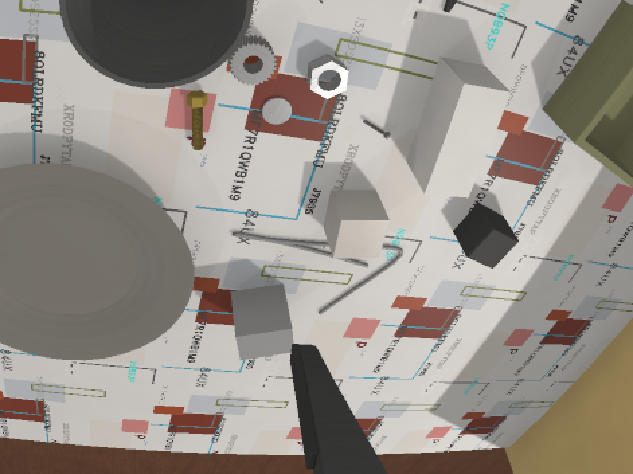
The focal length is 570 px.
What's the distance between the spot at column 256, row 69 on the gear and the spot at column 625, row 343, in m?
0.628
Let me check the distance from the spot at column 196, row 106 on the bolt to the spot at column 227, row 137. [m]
0.042
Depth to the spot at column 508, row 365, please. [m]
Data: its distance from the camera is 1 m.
1
